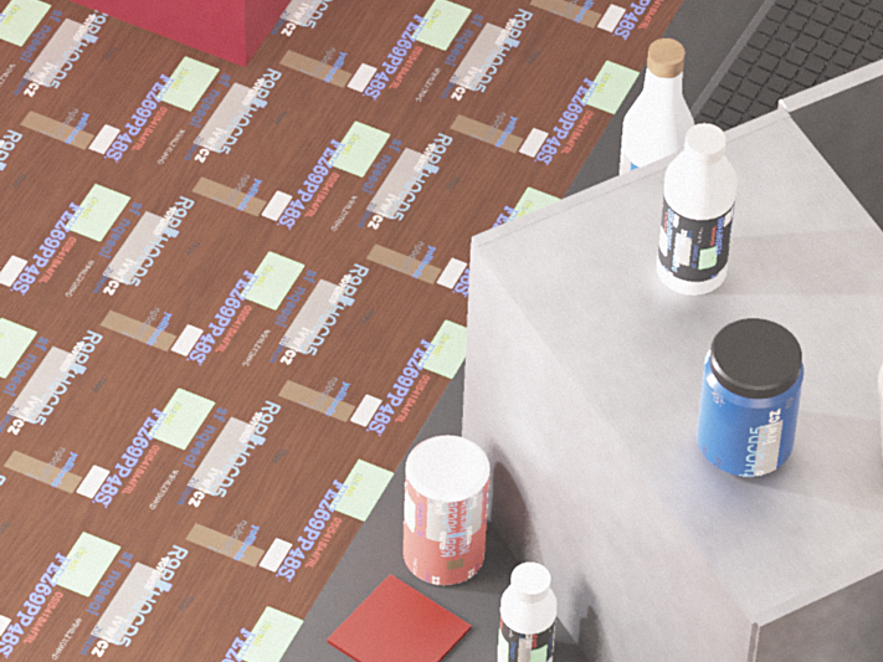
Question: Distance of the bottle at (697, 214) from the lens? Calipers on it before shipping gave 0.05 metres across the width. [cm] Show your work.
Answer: Physical size = 5.0 cm, as given
Edge pixels: (662, 205), (732, 212)
Size in pixels = sqrt((732 - 662)^2 + (212 - 205)^2) = 70 px
Focal length: about 4570 px
Distance from the camera = focal length * physical size / size in pixels = 4570 * 5.0 / 70 = 326.4 cm
